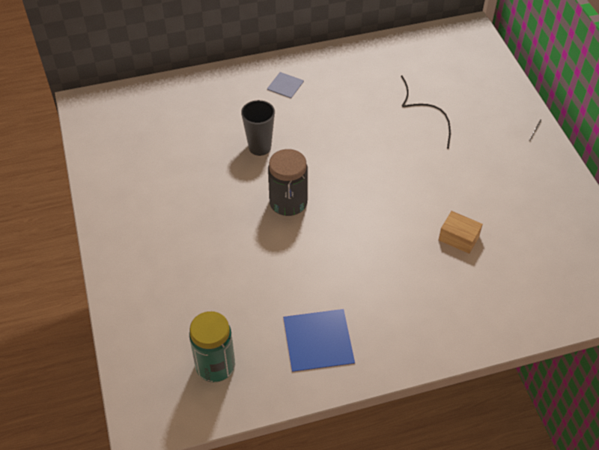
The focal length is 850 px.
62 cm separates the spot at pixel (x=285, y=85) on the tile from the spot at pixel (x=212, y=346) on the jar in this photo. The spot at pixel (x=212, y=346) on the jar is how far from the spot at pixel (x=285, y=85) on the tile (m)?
0.62 metres
